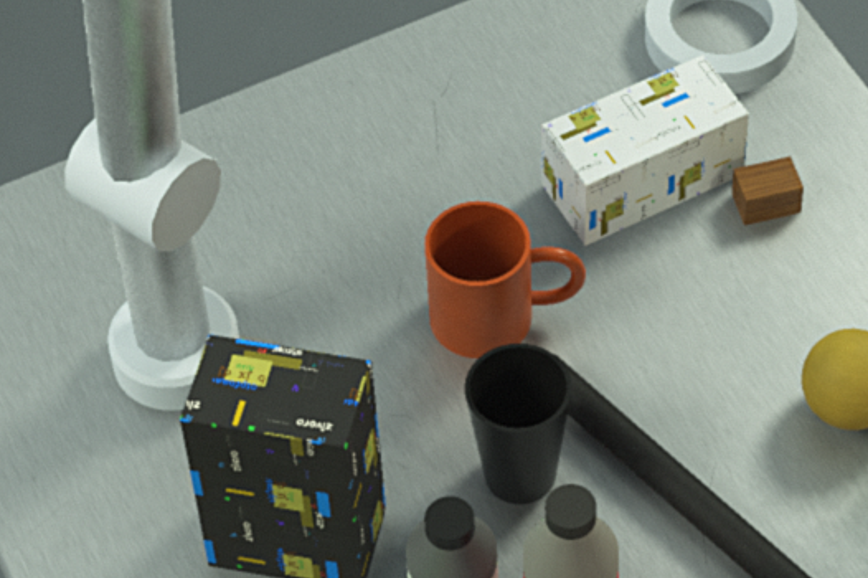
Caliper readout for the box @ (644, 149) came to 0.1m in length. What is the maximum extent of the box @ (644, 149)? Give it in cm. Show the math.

Physical size ≈ 10.0 cm, as given
So the length is 10.0 cm.
